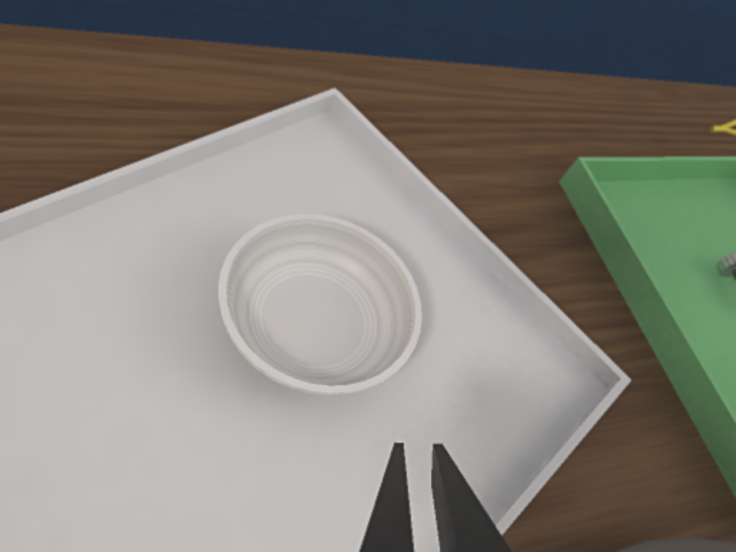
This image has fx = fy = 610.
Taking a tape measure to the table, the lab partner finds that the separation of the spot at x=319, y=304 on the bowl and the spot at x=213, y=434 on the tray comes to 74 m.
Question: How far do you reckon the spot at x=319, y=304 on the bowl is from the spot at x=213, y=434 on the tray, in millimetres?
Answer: That 74 m doesn't fit this picture. I'd estimate 74 mm.

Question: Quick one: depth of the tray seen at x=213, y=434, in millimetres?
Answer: roughly 234 mm

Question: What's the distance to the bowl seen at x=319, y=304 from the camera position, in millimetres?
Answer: roughly 276 mm

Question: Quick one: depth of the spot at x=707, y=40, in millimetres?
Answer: roughly 918 mm

